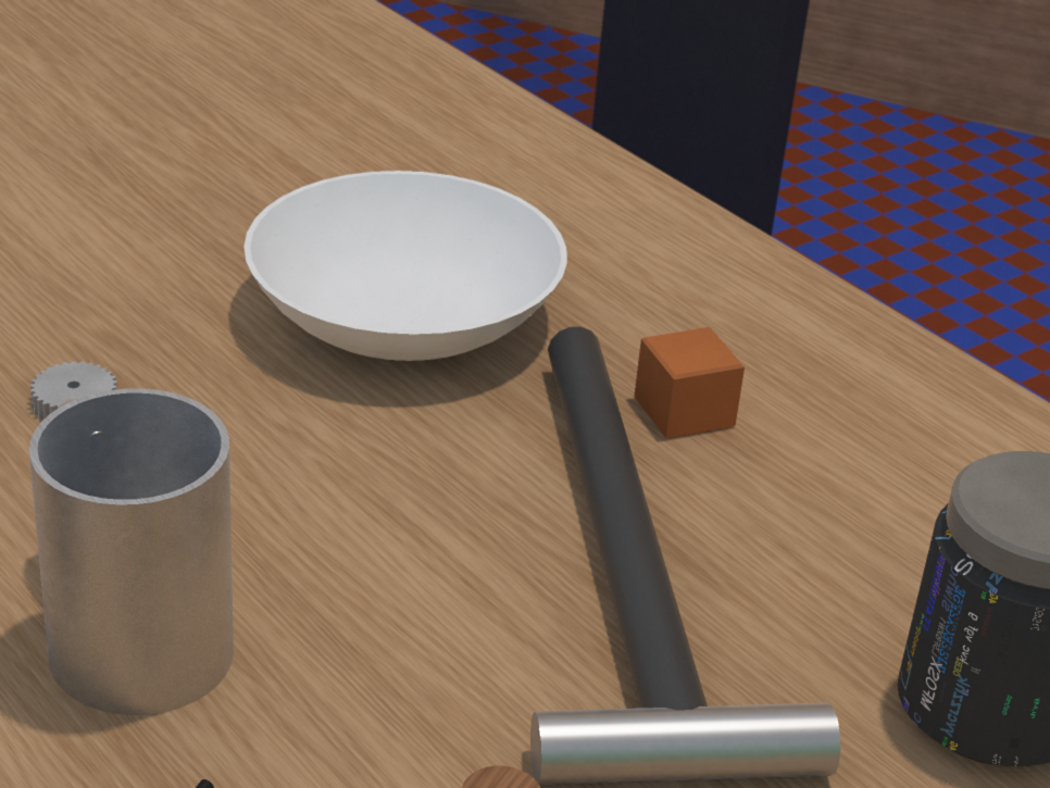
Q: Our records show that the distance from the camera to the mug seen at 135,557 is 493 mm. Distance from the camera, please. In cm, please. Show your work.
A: Depth ≈ 49.3 cm (your figure)
There's nothing to calculate: the depth is 49.3 cm.
